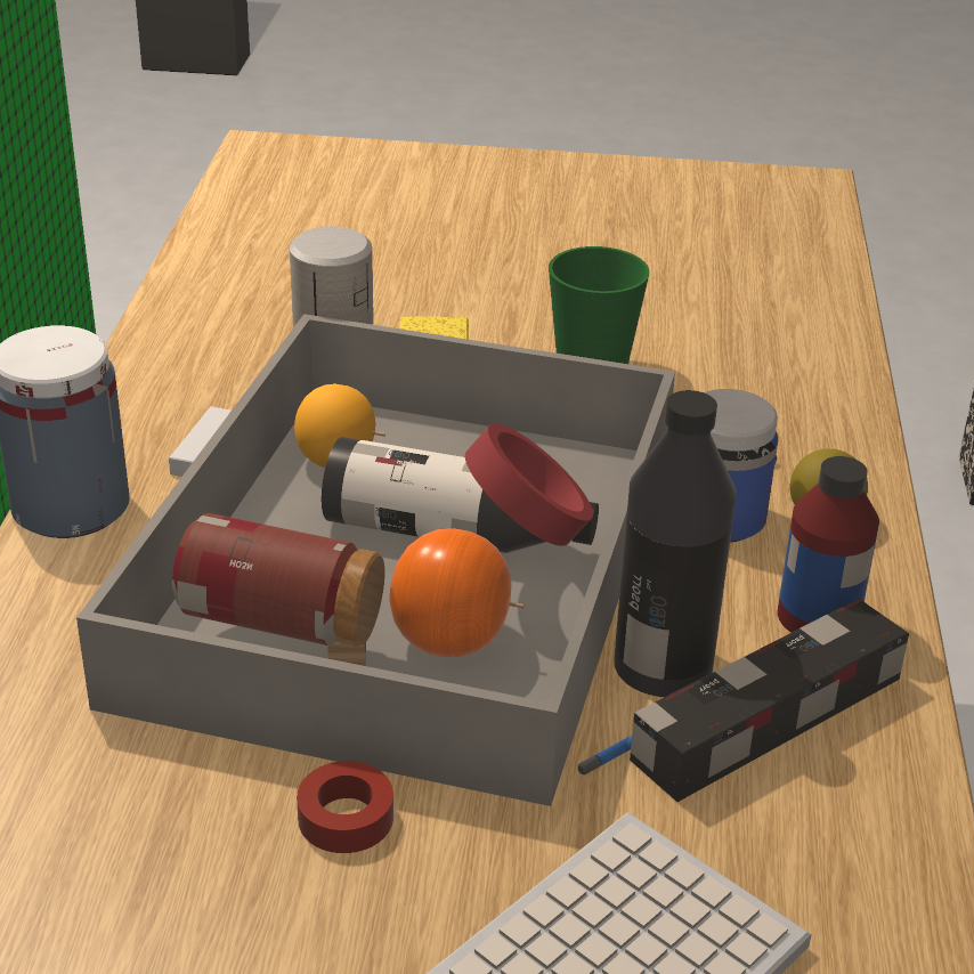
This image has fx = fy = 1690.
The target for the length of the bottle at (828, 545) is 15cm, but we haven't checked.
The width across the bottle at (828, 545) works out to 5.5cm.
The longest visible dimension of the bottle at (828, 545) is 11.1cm.
